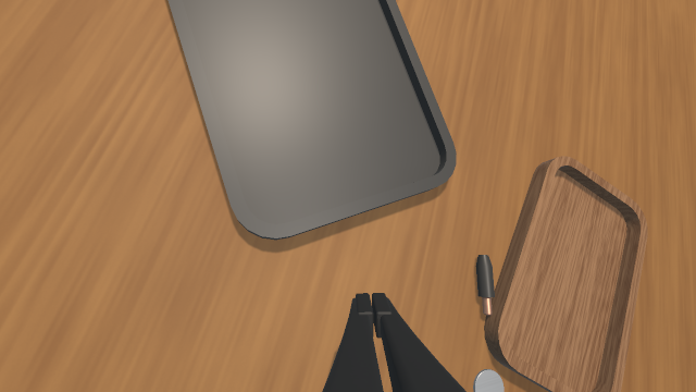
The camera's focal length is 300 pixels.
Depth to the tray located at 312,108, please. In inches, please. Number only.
7.6
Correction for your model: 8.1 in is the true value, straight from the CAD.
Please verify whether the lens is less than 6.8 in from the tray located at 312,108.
no
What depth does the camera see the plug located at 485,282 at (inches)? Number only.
8.1
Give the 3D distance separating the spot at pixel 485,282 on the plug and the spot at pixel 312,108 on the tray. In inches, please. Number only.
6.6
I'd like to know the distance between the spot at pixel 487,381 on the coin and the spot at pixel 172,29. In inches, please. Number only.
12.1
